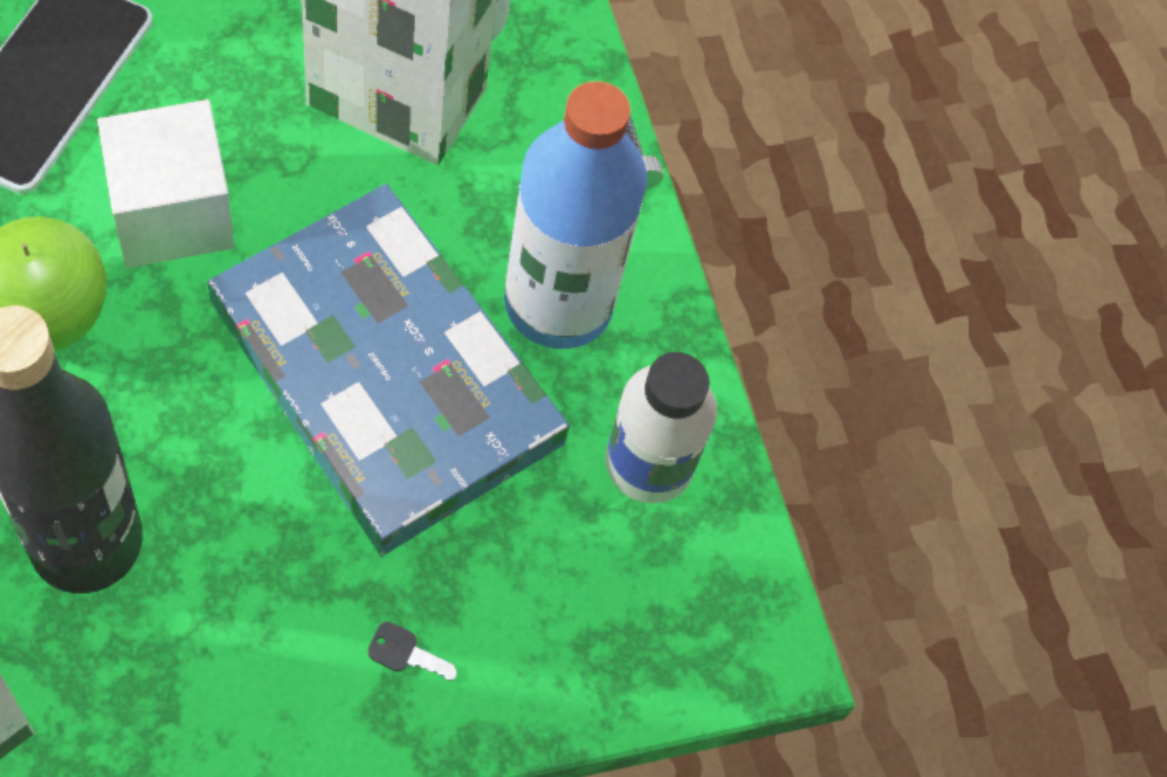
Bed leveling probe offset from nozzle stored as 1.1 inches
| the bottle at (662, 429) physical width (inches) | 1.8 |
